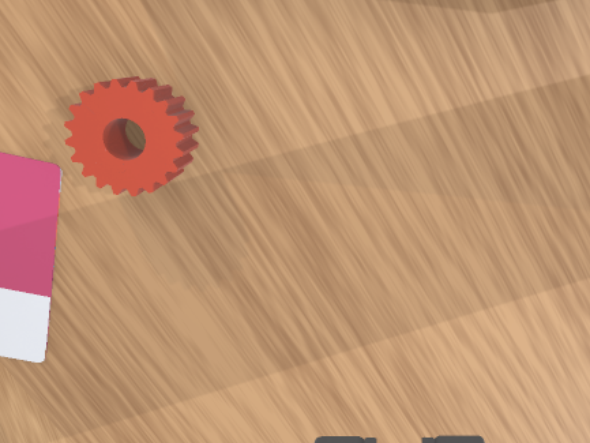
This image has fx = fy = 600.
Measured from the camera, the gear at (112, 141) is 227 millimeters away.
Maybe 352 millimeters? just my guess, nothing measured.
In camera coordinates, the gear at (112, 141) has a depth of 227 millimeters.
